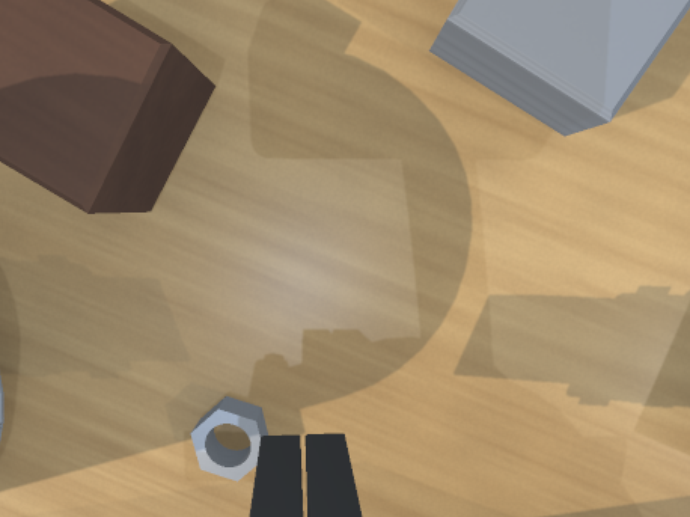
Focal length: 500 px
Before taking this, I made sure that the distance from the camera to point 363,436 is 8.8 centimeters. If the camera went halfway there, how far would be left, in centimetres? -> 4.4
